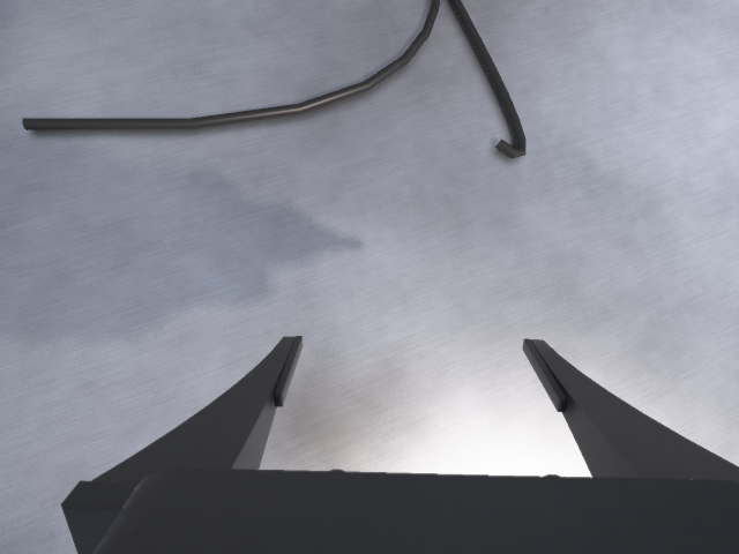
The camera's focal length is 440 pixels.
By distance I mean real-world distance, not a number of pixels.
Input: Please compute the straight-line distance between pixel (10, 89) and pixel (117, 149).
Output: Roughly 61 mm
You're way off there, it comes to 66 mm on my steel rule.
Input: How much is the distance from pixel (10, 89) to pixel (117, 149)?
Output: 66 mm
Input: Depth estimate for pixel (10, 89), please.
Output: Roughly 241 mm
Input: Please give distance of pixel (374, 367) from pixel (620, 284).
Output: Roughly 156 mm
